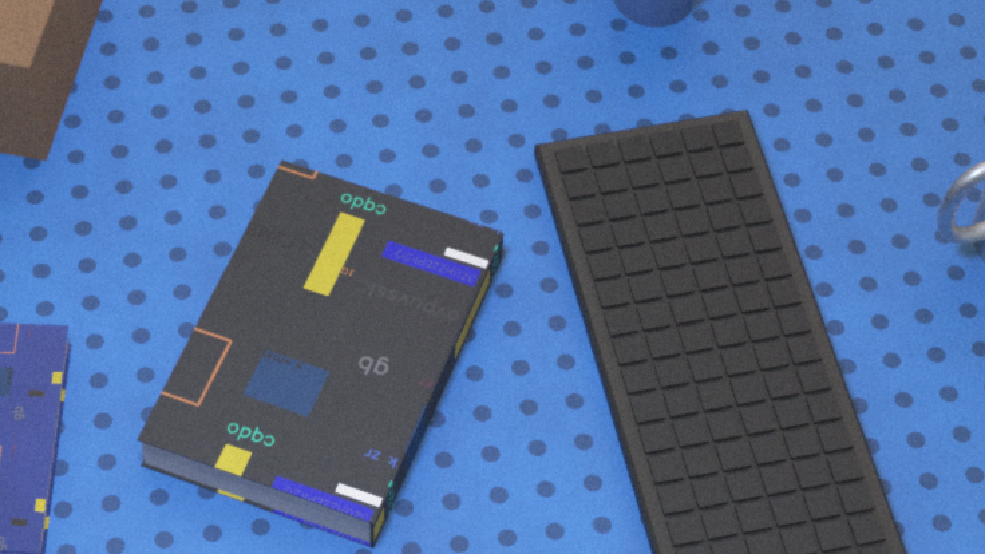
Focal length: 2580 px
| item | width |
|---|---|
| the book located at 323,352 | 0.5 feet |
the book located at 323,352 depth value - 5 feet
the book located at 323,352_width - 0.5 feet
